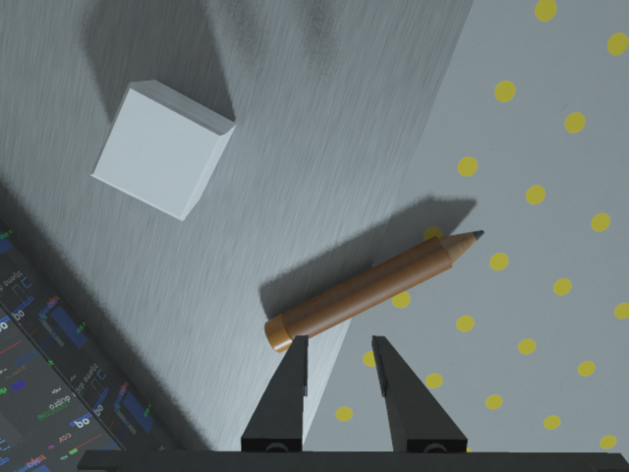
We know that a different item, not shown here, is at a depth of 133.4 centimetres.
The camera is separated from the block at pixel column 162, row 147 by 18.4 centimetres.
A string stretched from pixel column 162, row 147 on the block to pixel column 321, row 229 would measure 8 centimetres.
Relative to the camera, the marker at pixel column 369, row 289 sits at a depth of 22.6 centimetres.
